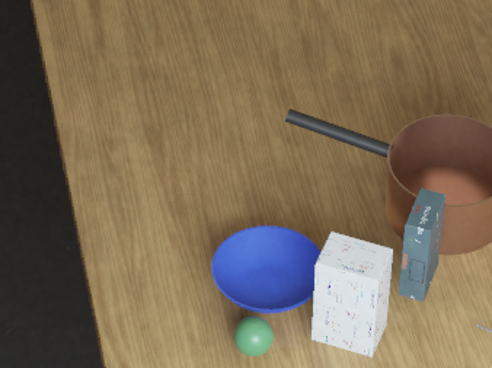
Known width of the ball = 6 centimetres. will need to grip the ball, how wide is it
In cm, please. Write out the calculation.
Physical size = 6.0 cm (given)
No estimate is needed, so the answer is 6.0 cm.
